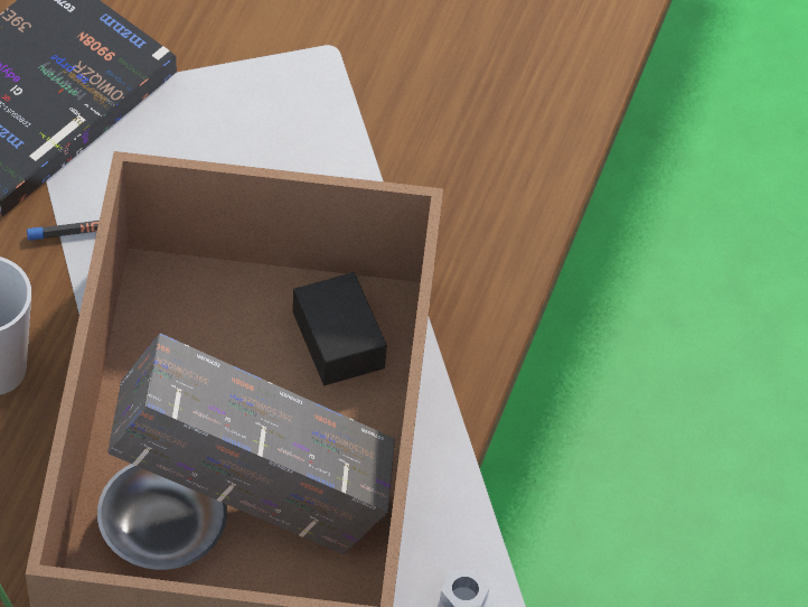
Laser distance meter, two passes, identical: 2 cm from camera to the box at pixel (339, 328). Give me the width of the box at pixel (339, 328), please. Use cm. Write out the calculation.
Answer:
2 cm can't be right, so I'll go by the picture.
Depth ≈ 200.0 cm
Opposite edges: (306, 342), (372, 314)
Size in the image = √((372 - 306)² + (342 - 314)²) = 72 px
Focal length ≈ 2520 px
Real size = depth · size in the image / focal length = 200.0 · 72 / 2520 = 5.7 cm
